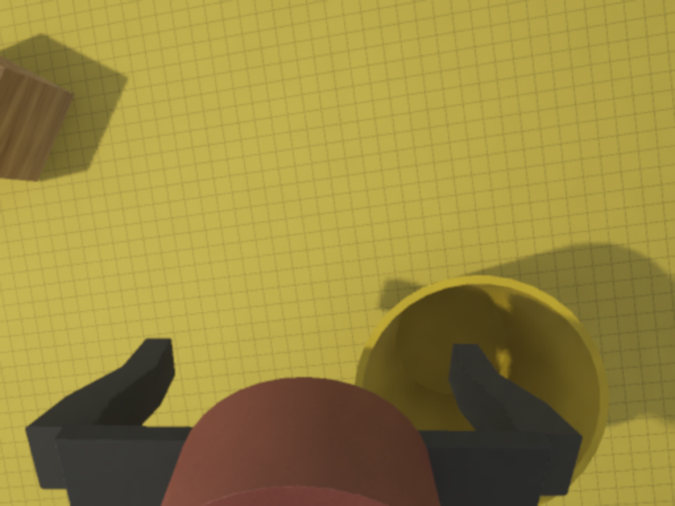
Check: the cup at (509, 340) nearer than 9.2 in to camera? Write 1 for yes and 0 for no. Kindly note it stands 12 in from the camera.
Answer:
0
